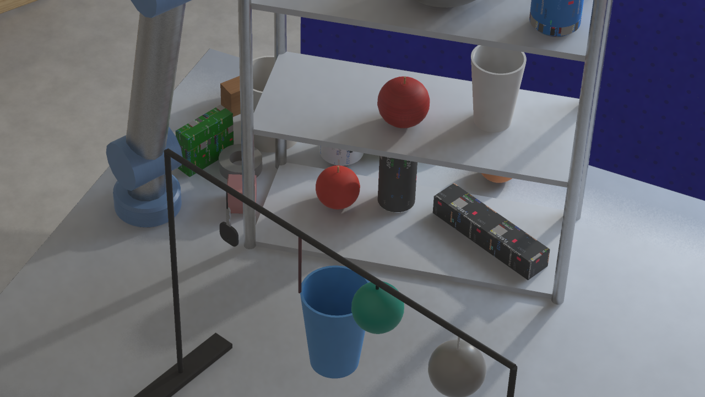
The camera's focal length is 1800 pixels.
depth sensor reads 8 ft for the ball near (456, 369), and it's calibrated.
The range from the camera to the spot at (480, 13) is 9 ft.
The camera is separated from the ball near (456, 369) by 8 ft.
